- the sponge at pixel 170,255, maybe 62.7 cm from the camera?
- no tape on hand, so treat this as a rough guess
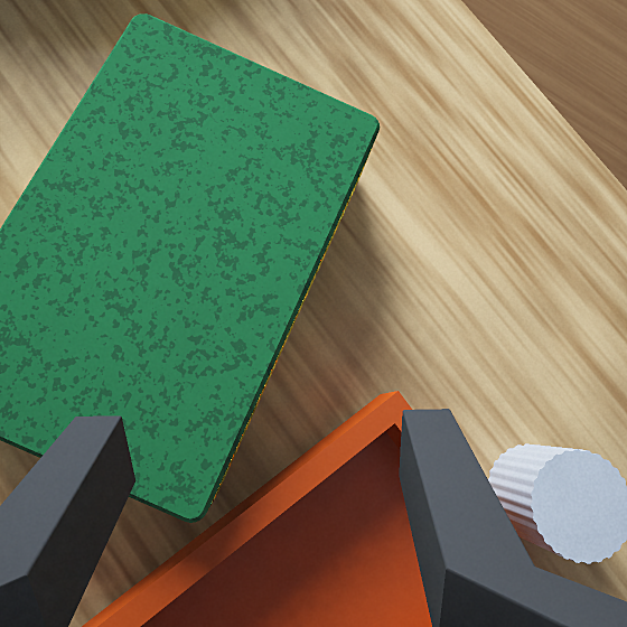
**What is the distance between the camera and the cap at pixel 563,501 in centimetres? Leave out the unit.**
12.6

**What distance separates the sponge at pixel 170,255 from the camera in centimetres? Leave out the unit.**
12.1

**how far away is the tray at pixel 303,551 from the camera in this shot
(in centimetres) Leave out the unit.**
13.8

